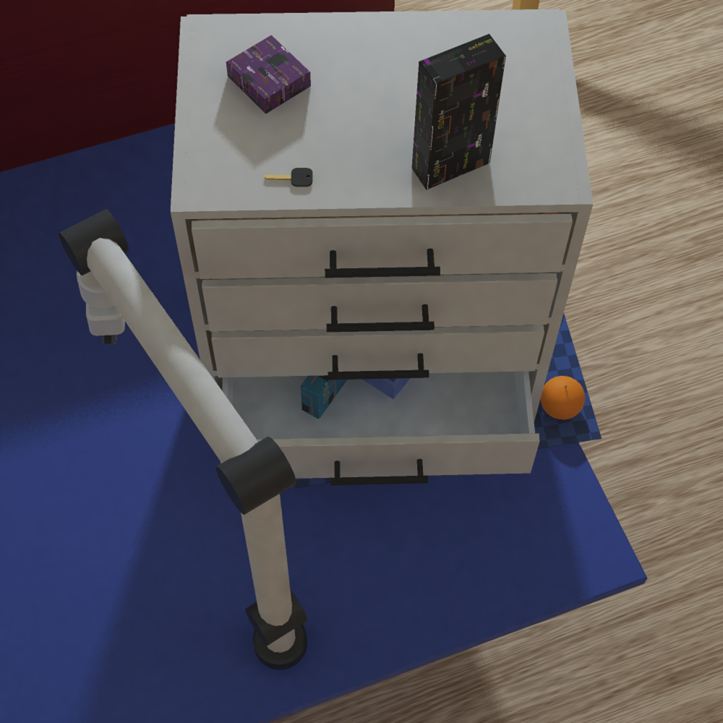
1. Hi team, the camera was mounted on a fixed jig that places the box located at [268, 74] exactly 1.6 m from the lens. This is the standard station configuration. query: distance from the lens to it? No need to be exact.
1.6 m
